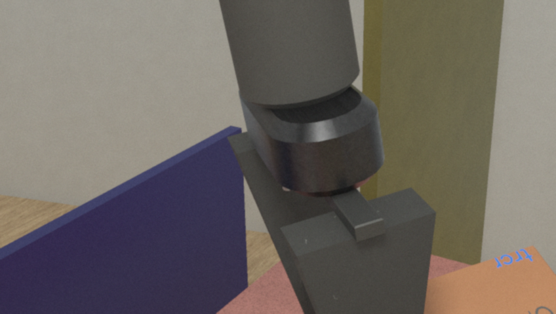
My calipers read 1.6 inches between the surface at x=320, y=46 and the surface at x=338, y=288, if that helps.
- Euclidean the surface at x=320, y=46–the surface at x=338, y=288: 1.6 inches
